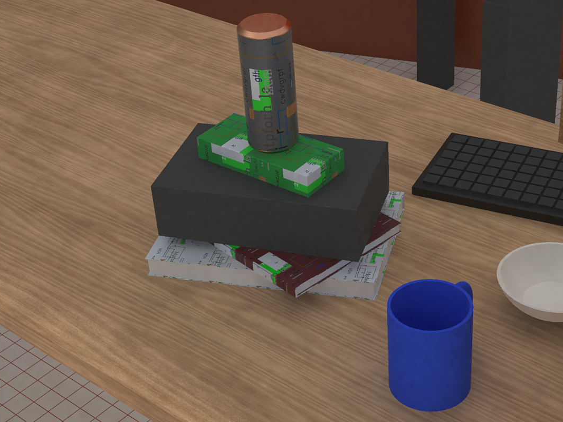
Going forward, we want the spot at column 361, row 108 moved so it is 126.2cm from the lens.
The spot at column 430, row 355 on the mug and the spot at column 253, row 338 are 20.6cm apart.
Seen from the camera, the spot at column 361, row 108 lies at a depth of 144.5cm.
